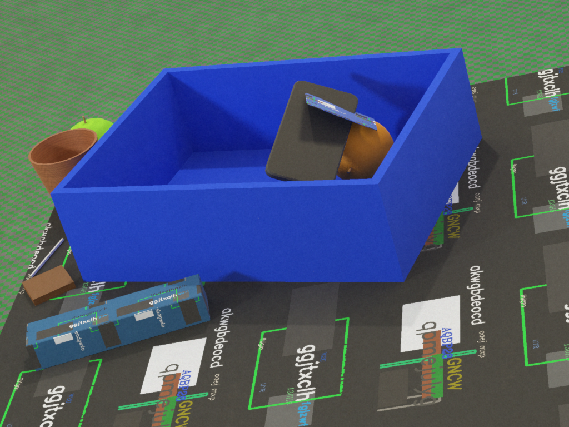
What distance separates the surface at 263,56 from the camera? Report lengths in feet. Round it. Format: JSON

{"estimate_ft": 14}

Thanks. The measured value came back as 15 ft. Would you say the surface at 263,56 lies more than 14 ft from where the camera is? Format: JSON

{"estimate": true}

